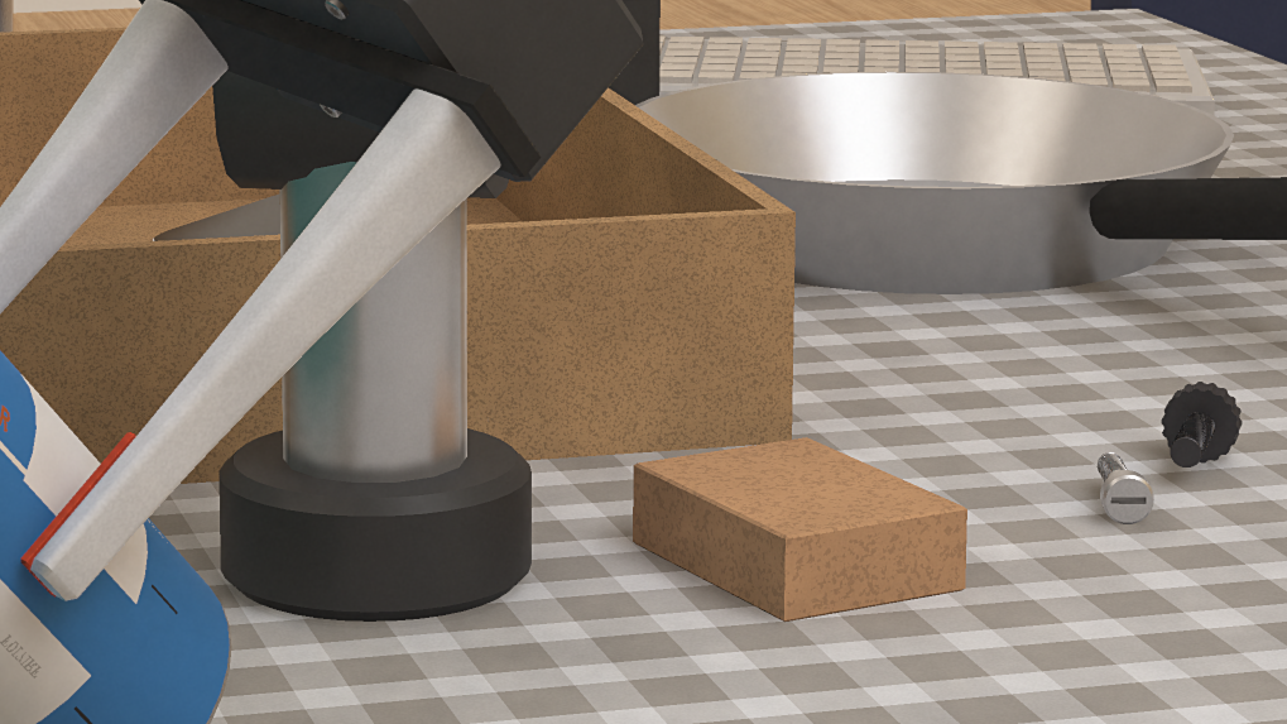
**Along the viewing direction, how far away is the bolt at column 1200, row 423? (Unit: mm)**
About 1182 millimeters

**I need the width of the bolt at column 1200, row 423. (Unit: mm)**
About 25 millimeters

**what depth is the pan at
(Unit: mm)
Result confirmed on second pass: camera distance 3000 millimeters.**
3000 millimeters

